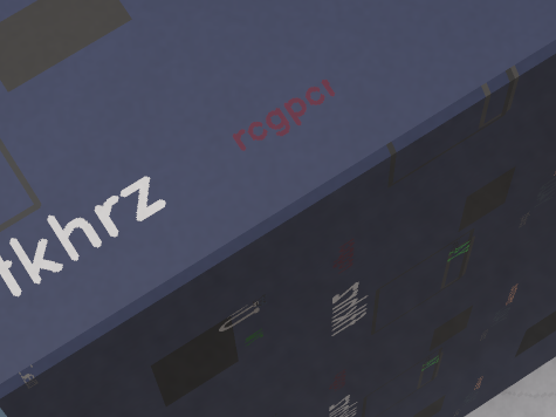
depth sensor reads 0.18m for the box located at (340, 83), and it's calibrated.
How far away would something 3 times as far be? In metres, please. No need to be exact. 0.54m
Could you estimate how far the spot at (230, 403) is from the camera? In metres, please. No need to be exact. 0.23m
